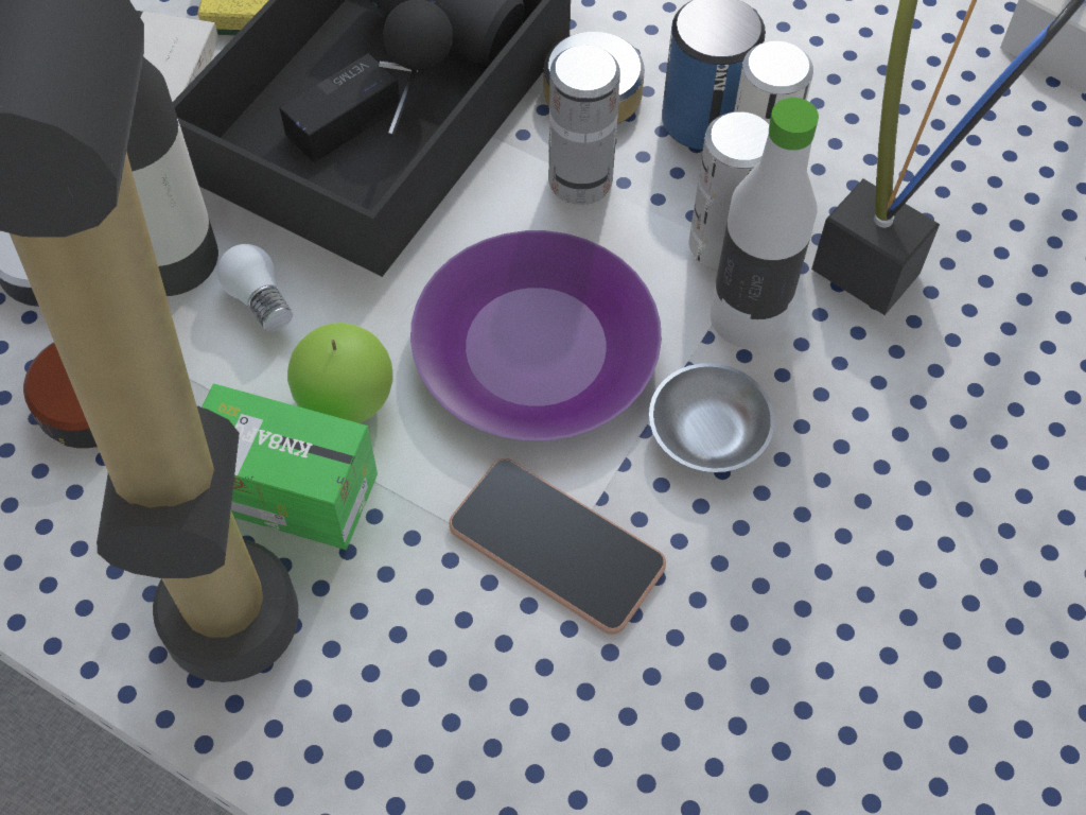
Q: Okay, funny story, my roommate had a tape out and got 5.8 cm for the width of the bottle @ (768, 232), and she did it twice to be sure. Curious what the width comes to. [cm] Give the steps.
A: Actual size = 5.8 cm (given)
So the width is 5.8 cm.
